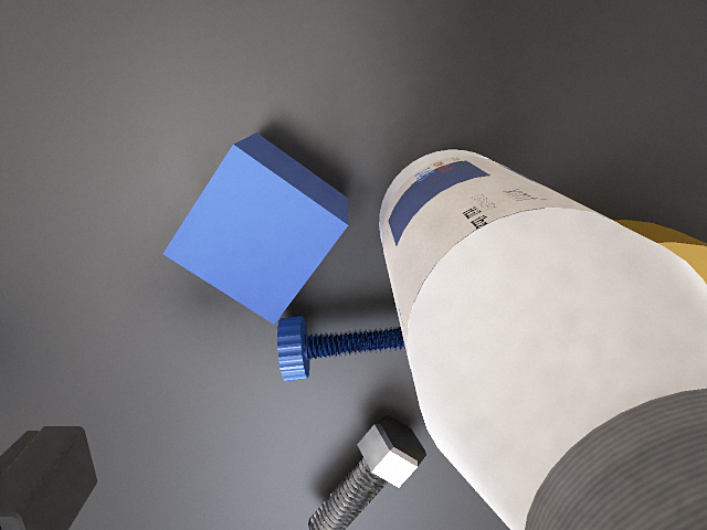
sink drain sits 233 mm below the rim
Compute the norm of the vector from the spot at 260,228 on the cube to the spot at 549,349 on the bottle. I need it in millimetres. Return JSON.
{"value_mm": 83}
